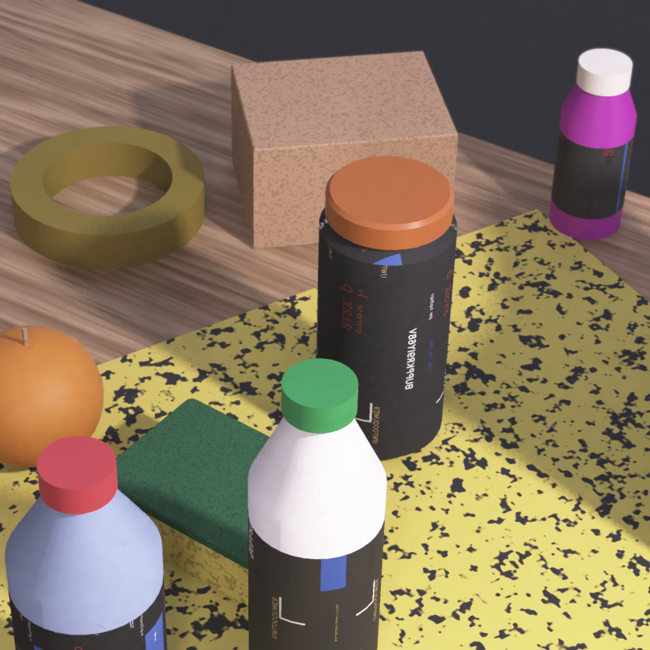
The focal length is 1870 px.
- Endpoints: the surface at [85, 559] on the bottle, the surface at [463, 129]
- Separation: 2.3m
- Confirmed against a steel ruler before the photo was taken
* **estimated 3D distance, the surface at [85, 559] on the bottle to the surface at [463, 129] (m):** 2.3
